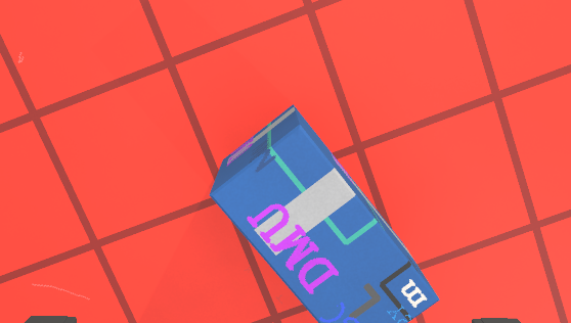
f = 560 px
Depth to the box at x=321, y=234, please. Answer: 0.171 m
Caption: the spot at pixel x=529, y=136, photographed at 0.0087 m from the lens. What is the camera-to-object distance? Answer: 0.0087 m can't be right. It looks like about 0.219 m.
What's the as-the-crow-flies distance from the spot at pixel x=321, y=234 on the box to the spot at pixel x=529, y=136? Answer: 0.102 m
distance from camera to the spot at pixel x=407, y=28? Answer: 0.208 m
